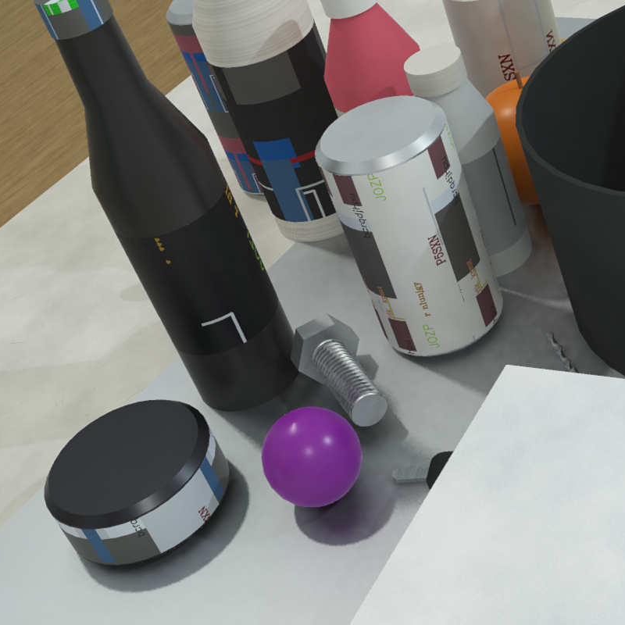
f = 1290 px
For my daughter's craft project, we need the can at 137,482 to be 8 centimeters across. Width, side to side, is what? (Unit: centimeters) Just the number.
8.2

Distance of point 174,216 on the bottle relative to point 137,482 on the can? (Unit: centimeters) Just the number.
12.6

